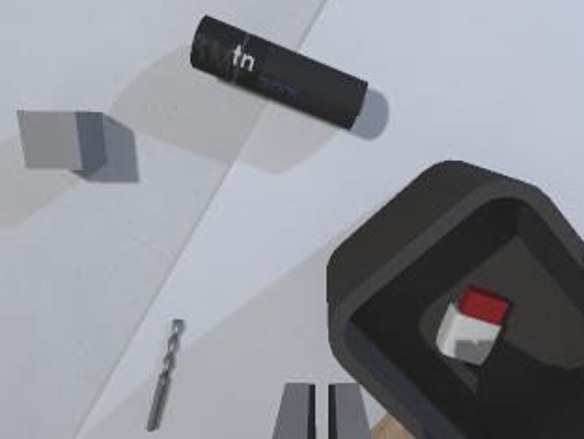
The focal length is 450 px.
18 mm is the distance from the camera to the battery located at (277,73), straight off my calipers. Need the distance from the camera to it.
About 18 centimeters, going by the photo. Is 18 mm a typo?
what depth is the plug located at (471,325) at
20 centimeters.
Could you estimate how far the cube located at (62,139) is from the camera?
20 centimeters.
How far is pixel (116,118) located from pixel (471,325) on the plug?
19 centimeters.
